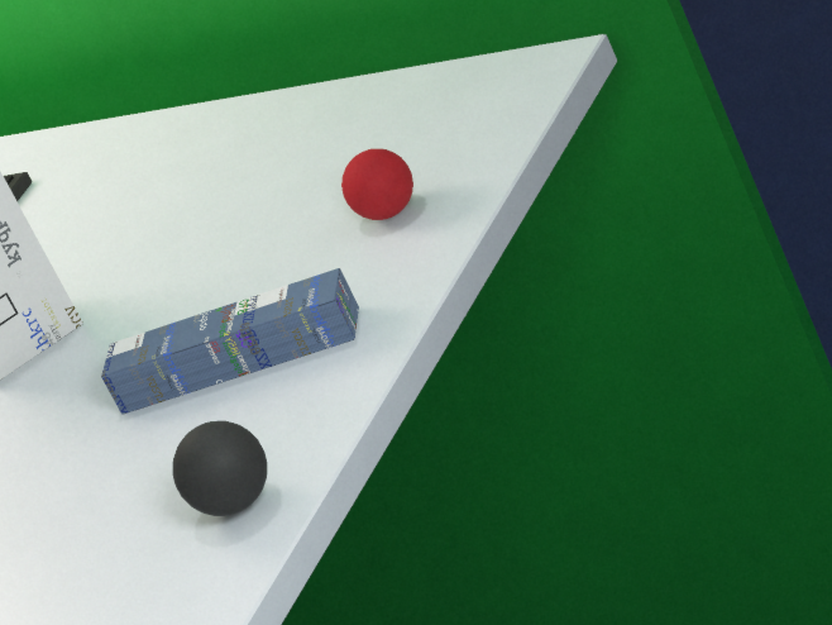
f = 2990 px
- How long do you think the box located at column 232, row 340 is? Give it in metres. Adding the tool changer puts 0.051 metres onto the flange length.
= 0.2
